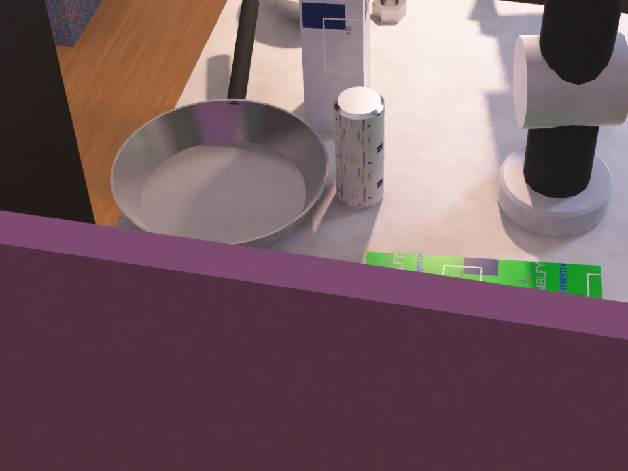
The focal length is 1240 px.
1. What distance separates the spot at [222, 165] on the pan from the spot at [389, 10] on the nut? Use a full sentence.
Going straight from the spot at [222, 165] on the pan to the spot at [389, 10] on the nut covers 34cm.
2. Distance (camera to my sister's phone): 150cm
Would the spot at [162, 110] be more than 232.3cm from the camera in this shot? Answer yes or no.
yes
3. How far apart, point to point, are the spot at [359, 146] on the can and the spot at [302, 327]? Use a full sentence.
Measured in 3D, the distance from the spot at [359, 146] on the can to the spot at [302, 327] is 76.9cm.
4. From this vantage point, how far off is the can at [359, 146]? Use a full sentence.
The distance from the camera to the can at [359, 146] is 129.5cm.
